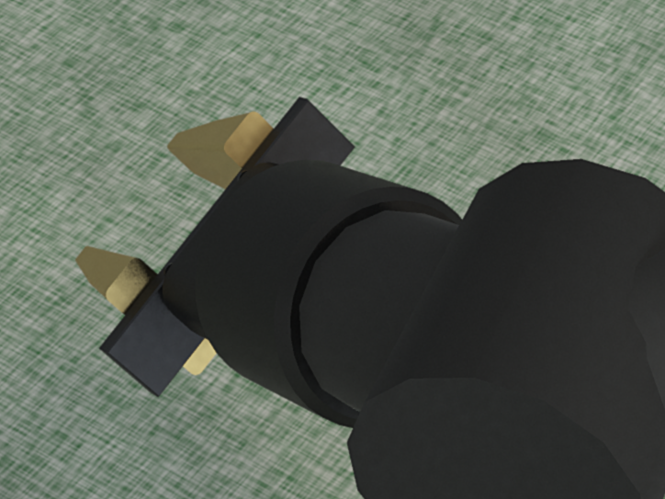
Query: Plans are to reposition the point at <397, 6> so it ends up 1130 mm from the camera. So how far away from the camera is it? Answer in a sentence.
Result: The point at <397, 6> has a depth from the camera of 1353 mm.
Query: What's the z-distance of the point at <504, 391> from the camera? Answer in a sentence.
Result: The point at <504, 391> has a depth from the camera of 465 mm.
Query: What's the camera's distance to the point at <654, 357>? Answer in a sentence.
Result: In camera coordinates, the point at <654, 357> has a depth of 483 mm.
